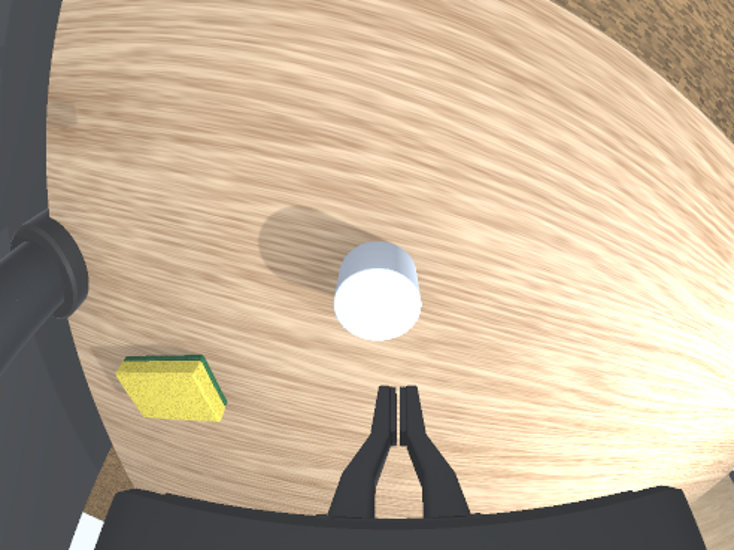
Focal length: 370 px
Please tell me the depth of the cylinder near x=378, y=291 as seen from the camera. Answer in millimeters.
about 204 millimetres
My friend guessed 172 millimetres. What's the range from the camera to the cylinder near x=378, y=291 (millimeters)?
about 204 millimetres
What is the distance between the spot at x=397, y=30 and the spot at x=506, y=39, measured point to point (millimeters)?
about 59 millimetres
